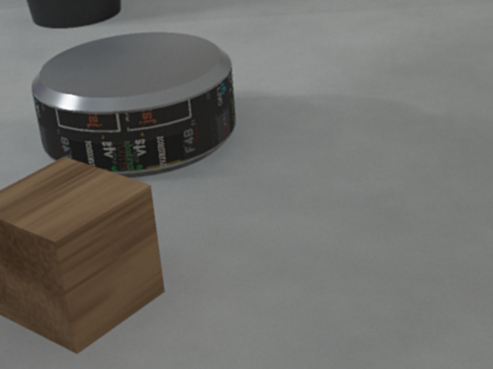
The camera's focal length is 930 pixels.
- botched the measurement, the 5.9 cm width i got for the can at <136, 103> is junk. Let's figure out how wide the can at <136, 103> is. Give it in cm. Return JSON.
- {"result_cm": 8.2}
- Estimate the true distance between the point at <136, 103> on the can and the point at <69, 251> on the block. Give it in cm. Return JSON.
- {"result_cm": 11}
